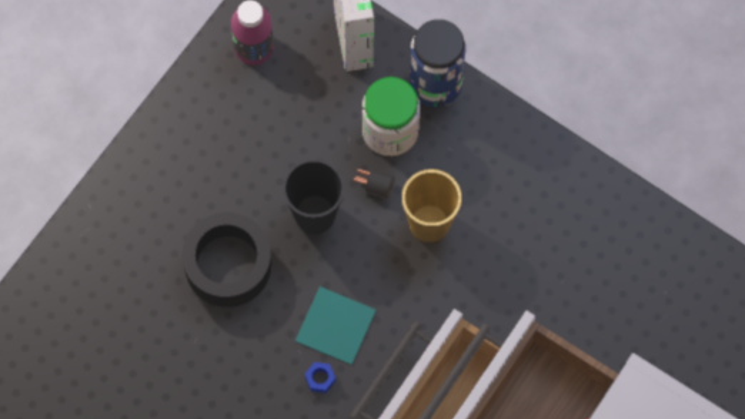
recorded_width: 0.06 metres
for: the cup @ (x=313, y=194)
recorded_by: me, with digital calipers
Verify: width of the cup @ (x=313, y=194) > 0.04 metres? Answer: yes
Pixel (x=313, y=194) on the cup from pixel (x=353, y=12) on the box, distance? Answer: It comes to 0.21 metres.
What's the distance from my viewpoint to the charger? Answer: Depth: 2.62 metres.
